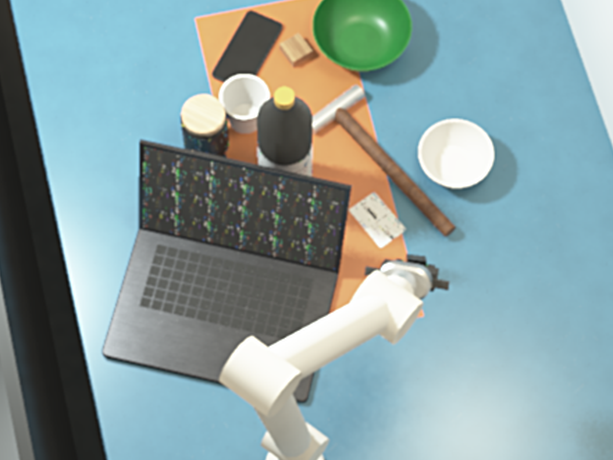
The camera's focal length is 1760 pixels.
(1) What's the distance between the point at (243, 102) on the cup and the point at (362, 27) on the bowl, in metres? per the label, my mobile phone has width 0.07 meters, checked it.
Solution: roughly 0.25 meters
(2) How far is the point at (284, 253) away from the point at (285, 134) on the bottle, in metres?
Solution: roughly 0.24 meters
